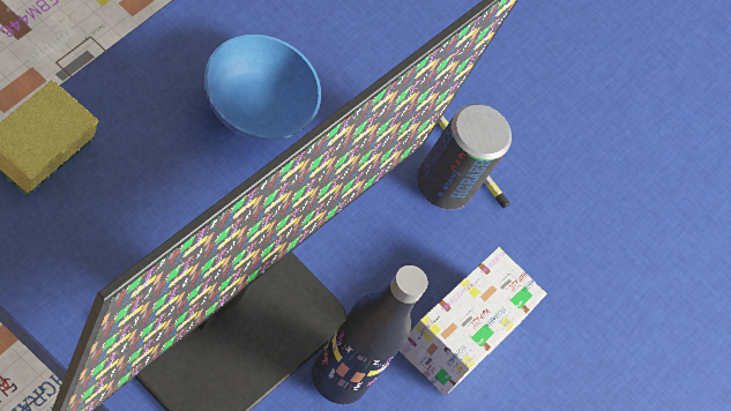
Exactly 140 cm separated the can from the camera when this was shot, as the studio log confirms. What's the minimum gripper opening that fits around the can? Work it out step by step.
Depth = 140.0 cm (as stated)
Opposite edges: (439, 139), (488, 175)
Apparent size = √((488 − 439)² + (175 − 139)²) = 61 px
Focal length ≈ 1780 px
True size = depth × apparent size / focal length = 140.0 × 61 / 1780 = 4.8 cm
